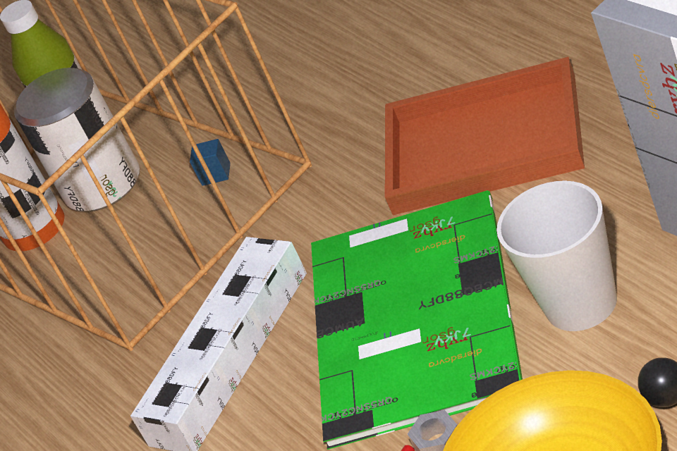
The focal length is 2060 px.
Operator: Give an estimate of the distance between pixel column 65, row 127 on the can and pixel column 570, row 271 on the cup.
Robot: 0.5 m
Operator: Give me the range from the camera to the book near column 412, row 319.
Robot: 1.55 m
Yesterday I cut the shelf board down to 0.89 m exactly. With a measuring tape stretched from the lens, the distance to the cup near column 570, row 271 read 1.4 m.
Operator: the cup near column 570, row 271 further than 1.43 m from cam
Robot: No
